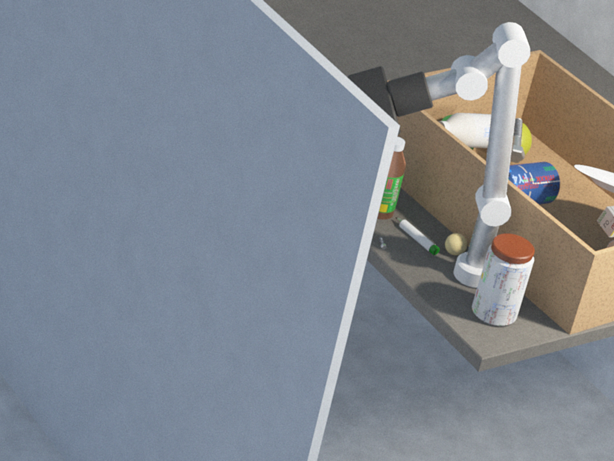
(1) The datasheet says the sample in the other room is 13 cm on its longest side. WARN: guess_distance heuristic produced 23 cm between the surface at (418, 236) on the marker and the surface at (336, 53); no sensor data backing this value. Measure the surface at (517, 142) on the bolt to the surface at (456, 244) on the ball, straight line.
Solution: approx. 33 cm
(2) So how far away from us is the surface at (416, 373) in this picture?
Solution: approx. 464 cm
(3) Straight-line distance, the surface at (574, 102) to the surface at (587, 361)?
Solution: approx. 85 cm
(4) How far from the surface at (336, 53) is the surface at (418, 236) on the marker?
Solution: approx. 68 cm
